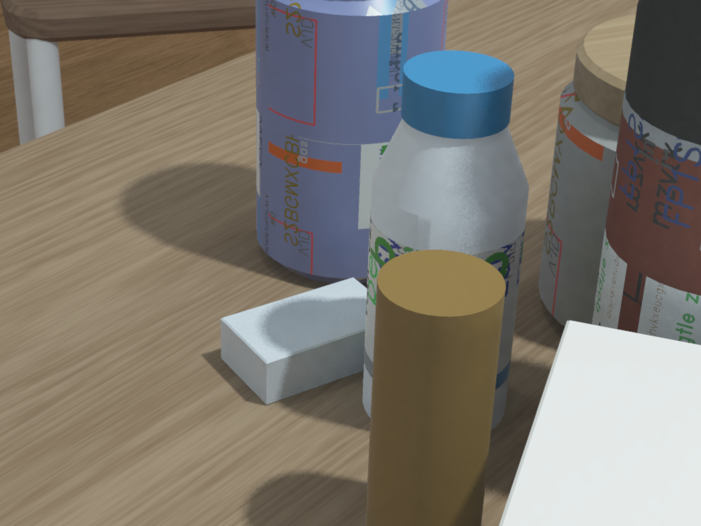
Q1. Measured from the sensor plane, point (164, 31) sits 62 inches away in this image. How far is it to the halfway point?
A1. 31 inches

